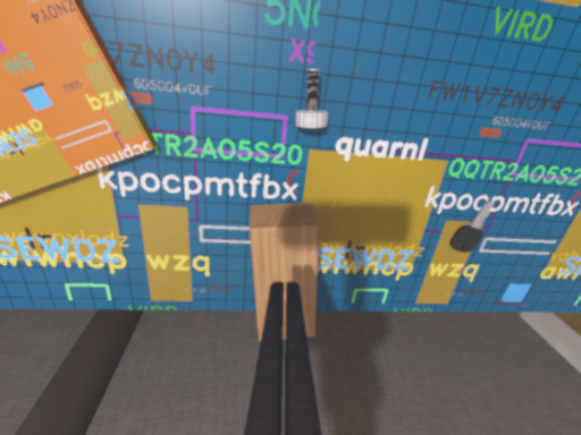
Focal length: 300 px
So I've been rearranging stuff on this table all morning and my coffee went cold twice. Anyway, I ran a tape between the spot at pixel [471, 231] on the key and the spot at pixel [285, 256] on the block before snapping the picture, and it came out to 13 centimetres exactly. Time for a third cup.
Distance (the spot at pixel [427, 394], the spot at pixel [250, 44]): 54.3 centimetres
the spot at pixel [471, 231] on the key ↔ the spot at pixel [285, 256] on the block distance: 13 centimetres
